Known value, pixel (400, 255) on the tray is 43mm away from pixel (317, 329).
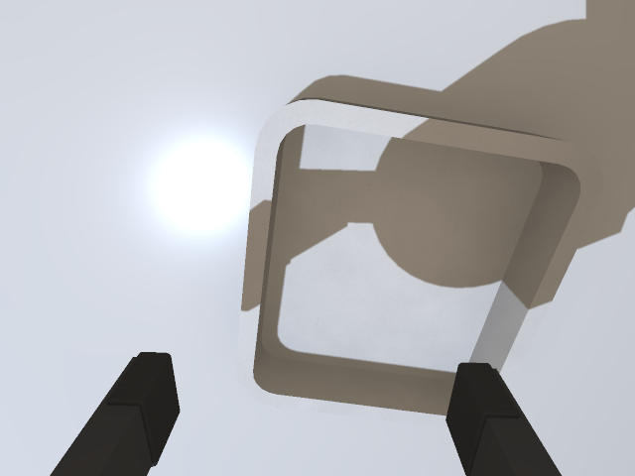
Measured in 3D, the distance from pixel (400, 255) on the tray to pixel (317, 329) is 43mm.
